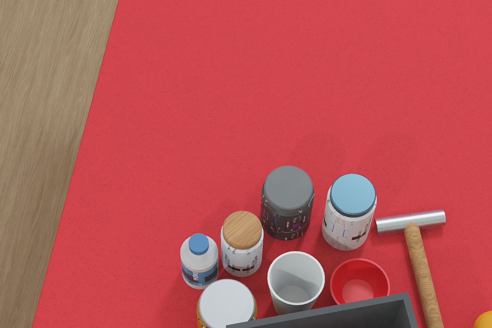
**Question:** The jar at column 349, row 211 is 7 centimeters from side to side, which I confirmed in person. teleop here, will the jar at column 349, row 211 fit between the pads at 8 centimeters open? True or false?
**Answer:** true

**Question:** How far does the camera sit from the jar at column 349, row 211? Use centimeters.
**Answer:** about 164 centimeters

